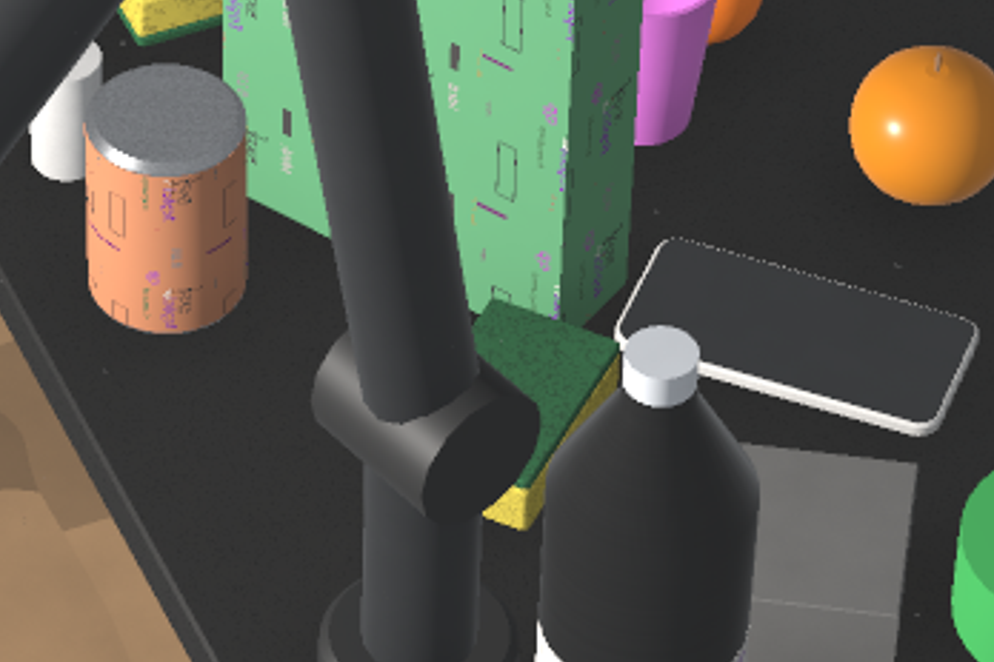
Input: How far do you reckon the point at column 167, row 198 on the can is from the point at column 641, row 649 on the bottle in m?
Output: Approximately 0.42 meters
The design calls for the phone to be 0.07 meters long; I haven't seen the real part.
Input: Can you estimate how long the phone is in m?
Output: Approximately 0.16 meters
